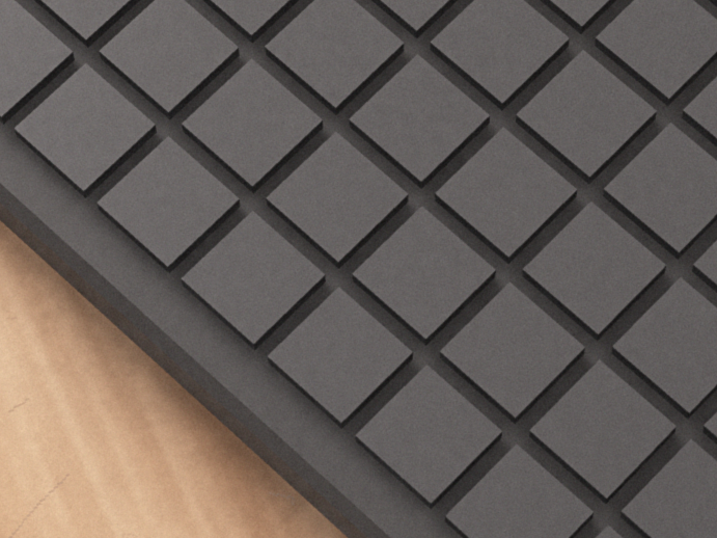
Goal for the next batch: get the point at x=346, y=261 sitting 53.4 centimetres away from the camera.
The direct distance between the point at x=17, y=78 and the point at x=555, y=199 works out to 8.9 centimetres.
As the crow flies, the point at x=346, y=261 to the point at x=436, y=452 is 3.6 centimetres.
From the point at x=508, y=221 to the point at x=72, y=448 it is 7.8 centimetres.
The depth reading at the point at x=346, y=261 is 50.2 centimetres.
